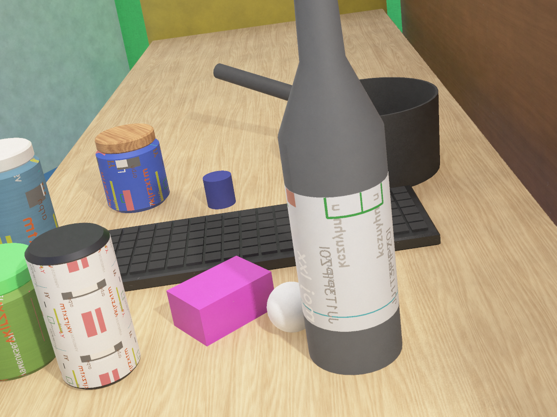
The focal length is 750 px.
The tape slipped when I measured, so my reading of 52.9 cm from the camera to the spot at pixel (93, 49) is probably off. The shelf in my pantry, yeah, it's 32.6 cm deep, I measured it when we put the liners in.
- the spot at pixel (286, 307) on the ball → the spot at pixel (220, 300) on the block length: 5.9 cm.
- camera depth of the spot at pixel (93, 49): 420.3 cm.
